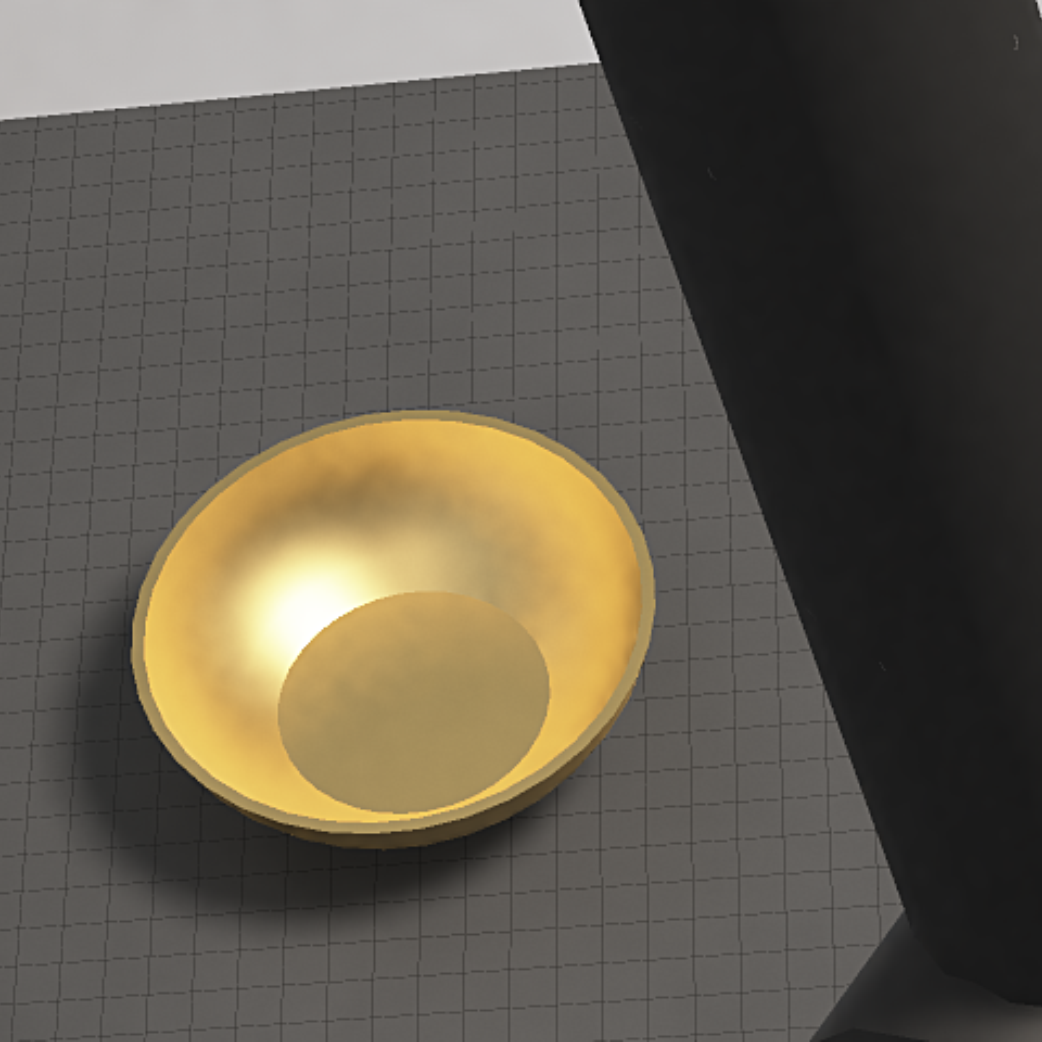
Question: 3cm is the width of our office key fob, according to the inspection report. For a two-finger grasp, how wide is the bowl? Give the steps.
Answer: Distance from the camera ≈ 127.6 cm
Edge pixels: (133, 629), (650, 629)
Size in pixels = 650 - 133 = 517 px
Focal length ≈ 5640 px
Physical size = distance from the camera × size in pixels / focal length = 127.6 × 517 / 5640 = 11.7 cm
